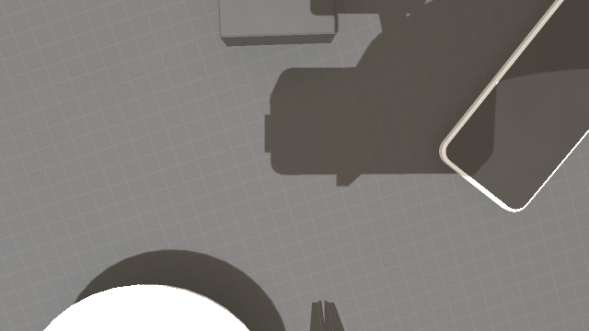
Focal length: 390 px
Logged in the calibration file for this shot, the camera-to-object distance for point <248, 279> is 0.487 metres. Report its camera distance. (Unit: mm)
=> 487 millimetres
